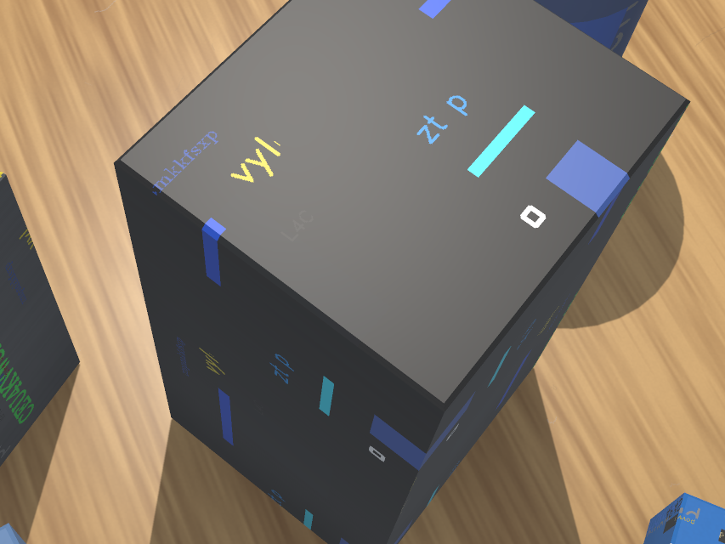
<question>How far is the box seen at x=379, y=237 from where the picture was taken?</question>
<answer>approximately 175 mm</answer>
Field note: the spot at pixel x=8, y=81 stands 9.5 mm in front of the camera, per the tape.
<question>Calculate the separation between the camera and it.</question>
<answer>About 330 mm, going by the photo. Is 9.5 mm a typo?</answer>
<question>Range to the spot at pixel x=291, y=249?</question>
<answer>approximately 173 mm</answer>
